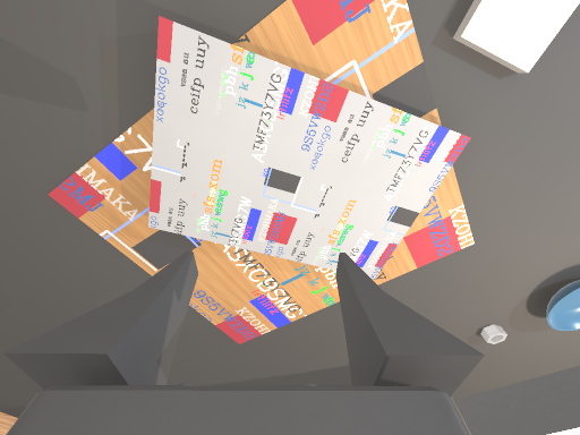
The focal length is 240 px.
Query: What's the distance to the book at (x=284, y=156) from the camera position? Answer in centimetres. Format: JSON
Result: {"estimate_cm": 20.2}
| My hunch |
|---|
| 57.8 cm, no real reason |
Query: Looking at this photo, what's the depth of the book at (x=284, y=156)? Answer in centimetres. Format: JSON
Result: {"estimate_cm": 20.2}
